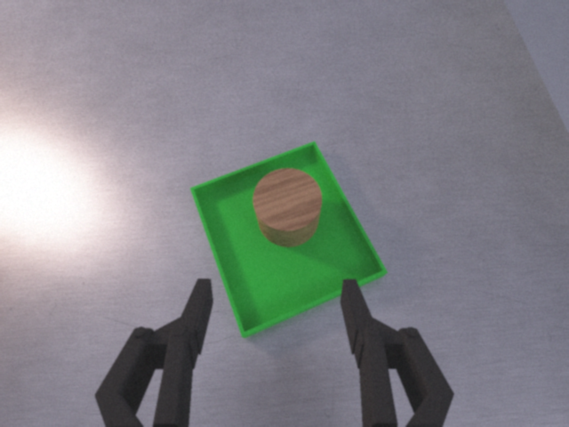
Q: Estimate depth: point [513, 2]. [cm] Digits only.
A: 168.4
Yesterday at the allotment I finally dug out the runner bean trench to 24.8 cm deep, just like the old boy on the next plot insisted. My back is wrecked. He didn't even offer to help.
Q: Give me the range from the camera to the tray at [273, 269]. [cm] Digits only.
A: 29.6
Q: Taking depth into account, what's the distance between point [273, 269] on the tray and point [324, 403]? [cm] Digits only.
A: 11.2
